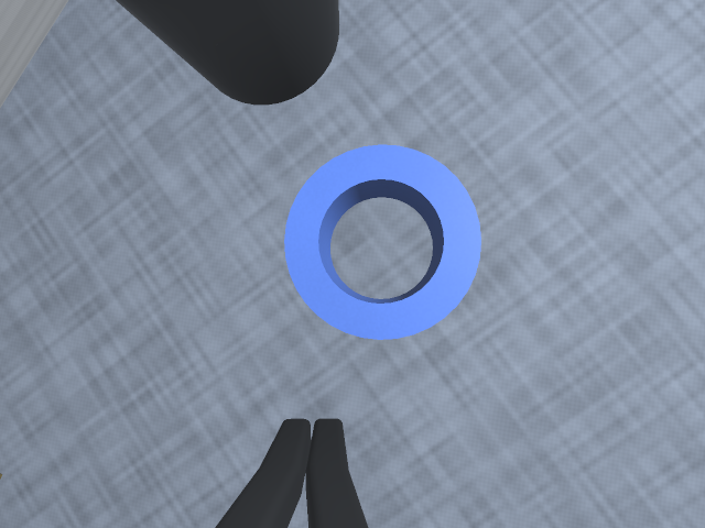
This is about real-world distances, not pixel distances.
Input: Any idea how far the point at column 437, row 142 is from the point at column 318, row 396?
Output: approximately 8.8 centimetres
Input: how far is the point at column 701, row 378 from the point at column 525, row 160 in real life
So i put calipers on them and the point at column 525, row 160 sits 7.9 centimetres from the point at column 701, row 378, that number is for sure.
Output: 7.9 centimetres
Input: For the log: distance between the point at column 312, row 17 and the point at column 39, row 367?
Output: approximately 14 centimetres
